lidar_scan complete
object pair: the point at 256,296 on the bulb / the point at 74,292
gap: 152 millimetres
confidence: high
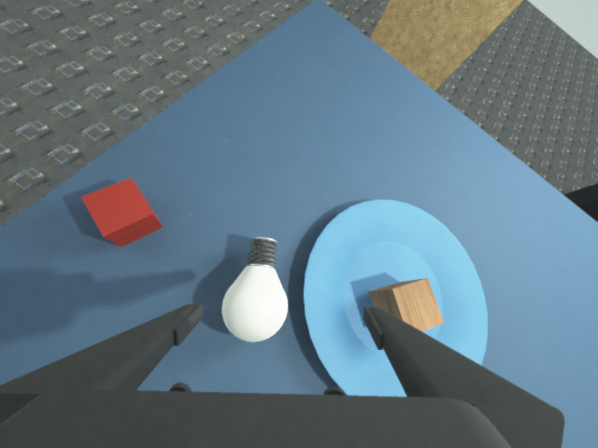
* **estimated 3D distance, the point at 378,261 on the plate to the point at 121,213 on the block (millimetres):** 252
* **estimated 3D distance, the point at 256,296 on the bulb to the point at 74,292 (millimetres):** 152
